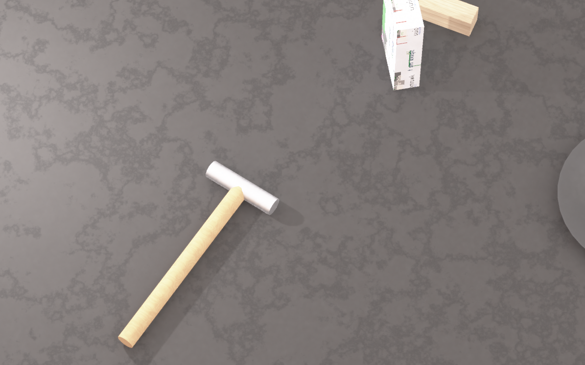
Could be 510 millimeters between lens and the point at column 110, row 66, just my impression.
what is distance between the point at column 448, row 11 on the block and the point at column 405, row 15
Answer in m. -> Roughly 0.18m.
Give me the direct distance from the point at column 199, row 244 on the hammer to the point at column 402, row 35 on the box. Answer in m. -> Roughly 0.41m.
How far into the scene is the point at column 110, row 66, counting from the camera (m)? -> Roughly 3.09m.
